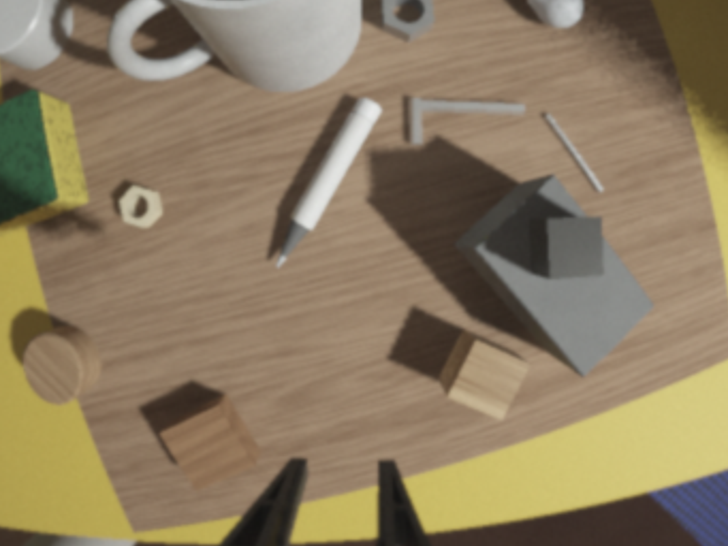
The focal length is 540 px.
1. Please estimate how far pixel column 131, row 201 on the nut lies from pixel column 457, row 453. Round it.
9 inches
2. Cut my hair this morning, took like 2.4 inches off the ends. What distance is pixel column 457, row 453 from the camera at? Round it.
11 inches
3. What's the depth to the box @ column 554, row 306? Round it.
9 inches
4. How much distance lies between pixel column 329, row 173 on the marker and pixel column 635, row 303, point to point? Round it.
6 inches
